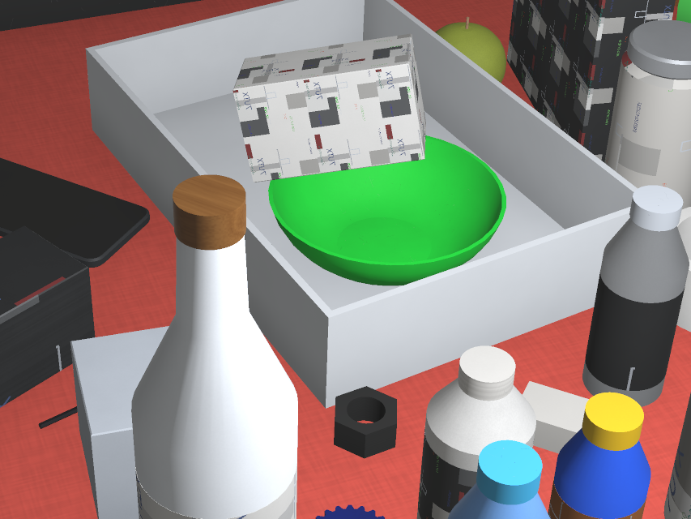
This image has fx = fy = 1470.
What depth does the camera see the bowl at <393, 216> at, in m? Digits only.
1.1
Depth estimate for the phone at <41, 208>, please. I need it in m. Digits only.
1.09
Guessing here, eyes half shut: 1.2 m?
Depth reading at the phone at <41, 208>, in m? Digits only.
1.09
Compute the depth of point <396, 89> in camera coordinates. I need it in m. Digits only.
1.01
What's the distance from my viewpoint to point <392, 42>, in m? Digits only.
1.04
